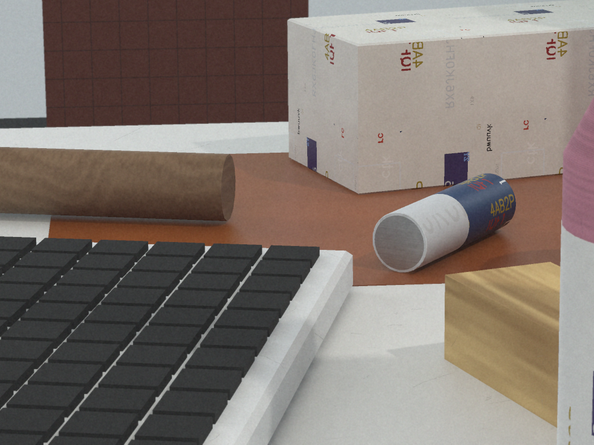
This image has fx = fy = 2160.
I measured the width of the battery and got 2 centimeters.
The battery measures 2 centimeters across.
